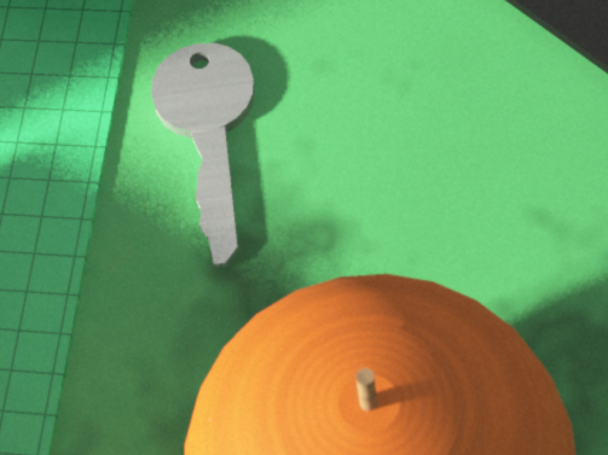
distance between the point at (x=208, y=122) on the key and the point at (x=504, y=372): 10 cm
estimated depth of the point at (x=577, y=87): 33.5 cm
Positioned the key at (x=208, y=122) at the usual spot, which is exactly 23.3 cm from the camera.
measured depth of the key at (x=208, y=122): 23.3 cm
